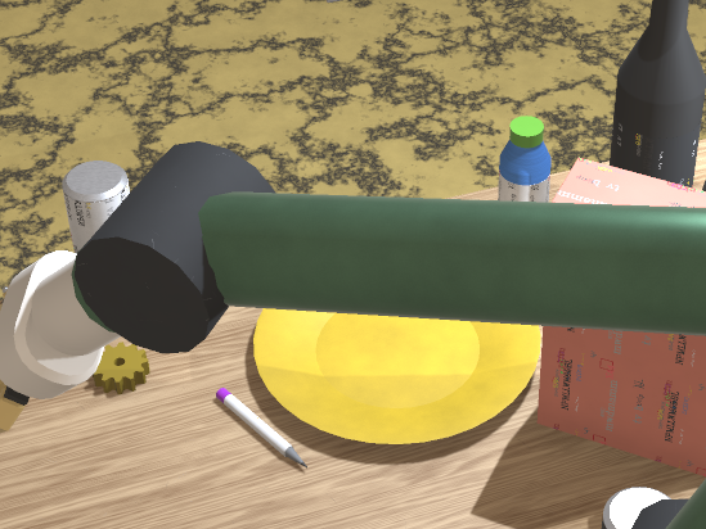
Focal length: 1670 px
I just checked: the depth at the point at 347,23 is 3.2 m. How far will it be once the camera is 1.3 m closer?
1.9 m
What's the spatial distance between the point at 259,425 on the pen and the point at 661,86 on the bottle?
0.4 m
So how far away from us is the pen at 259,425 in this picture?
1.4 m
